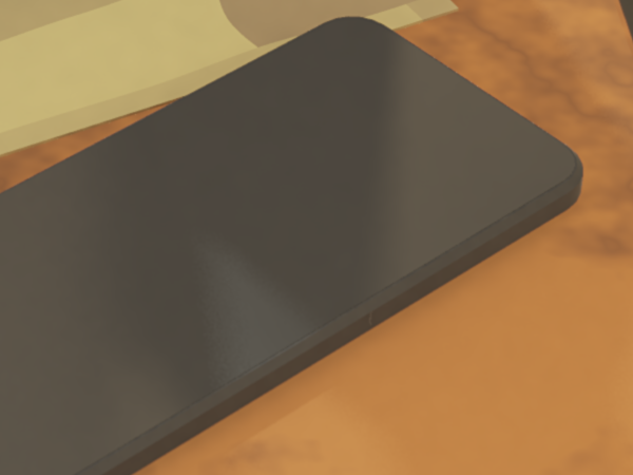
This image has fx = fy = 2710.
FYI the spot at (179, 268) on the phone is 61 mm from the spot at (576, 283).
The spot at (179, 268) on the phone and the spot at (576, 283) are 61 mm apart.
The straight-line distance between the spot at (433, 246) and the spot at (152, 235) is 42 mm.
